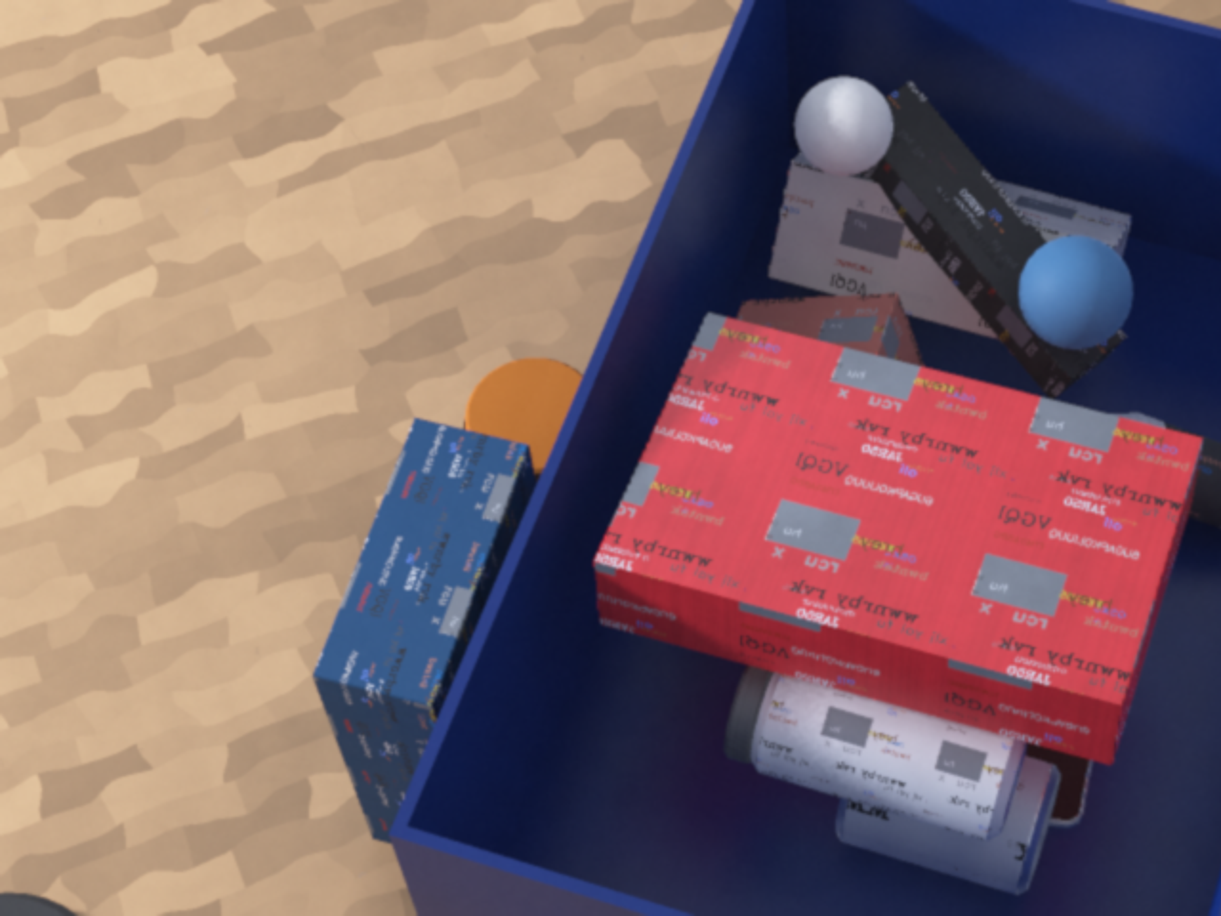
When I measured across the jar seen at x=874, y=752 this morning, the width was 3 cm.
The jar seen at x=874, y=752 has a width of 3 cm.
